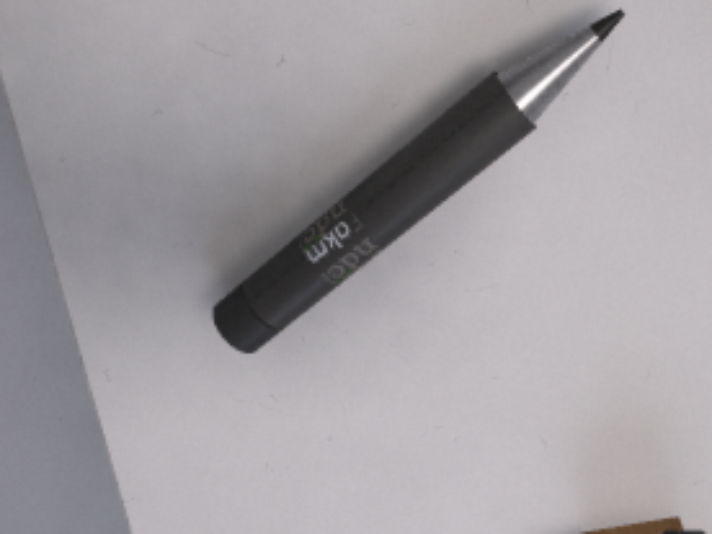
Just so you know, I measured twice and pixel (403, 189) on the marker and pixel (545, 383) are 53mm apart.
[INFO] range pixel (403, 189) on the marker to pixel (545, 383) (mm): 53
